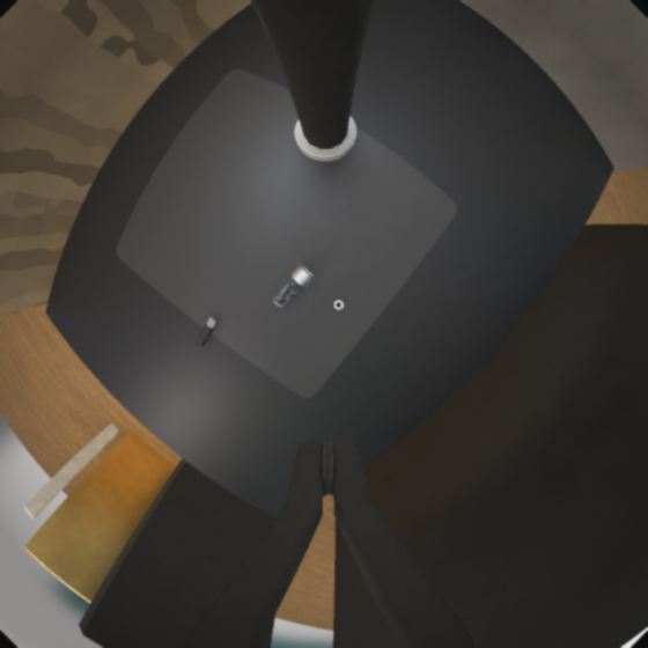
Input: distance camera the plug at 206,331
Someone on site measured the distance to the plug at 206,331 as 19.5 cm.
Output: 19.5 cm.
